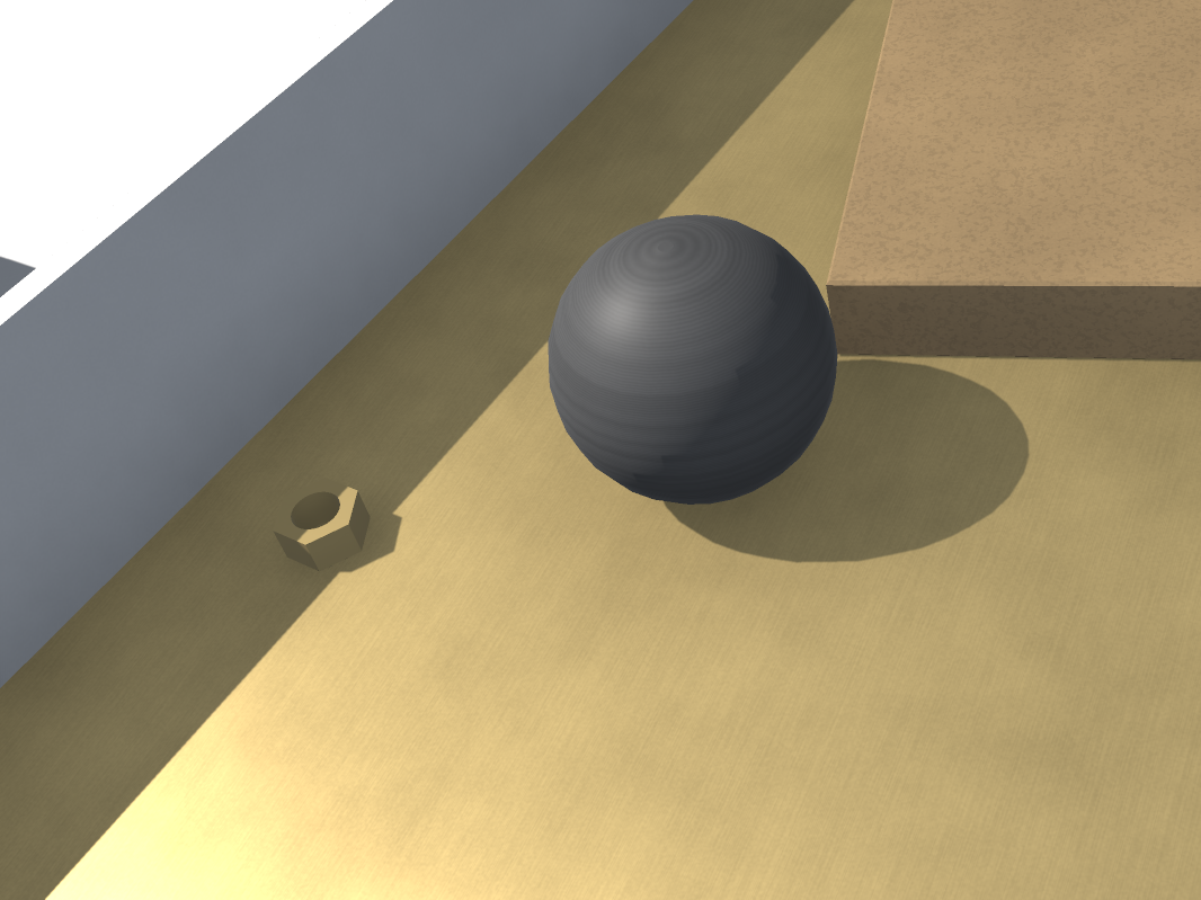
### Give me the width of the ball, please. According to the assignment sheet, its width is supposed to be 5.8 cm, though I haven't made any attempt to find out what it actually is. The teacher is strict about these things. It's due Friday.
6.4 cm

